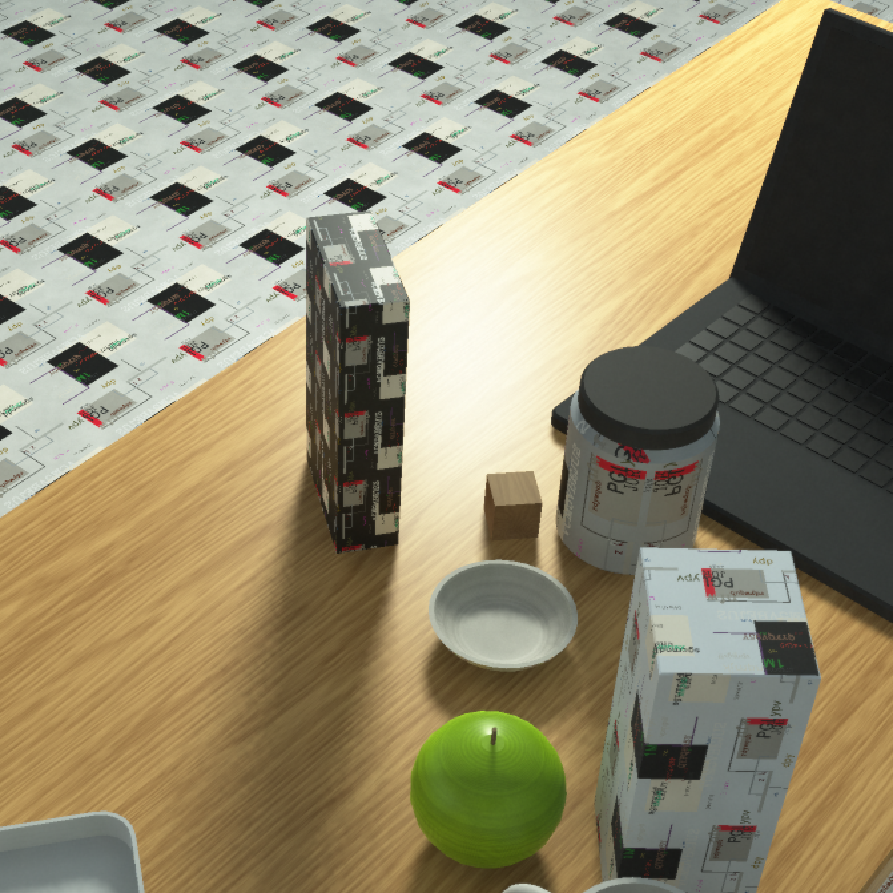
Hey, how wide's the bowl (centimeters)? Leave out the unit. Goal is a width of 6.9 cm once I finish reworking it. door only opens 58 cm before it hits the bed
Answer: 8.1
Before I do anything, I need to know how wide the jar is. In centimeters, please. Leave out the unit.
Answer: 8
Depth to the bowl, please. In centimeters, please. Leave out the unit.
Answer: 97.2
